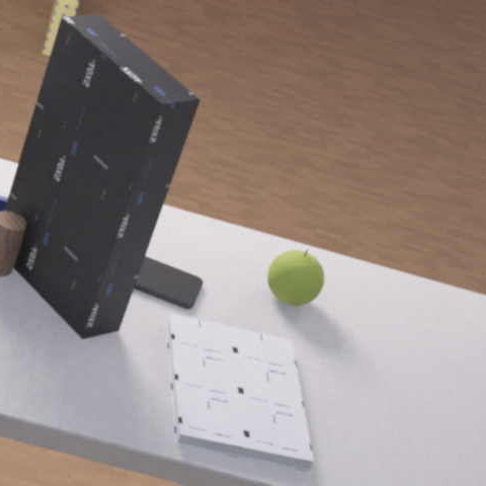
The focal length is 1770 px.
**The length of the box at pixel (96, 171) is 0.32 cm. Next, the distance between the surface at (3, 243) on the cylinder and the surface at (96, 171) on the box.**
Roughly 0.16 m in a straight line.

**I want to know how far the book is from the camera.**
It's about 1.98 m away.

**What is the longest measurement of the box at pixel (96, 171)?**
I think there's been a mix-up: it looks like 0.32 m, not 0.32 cm.

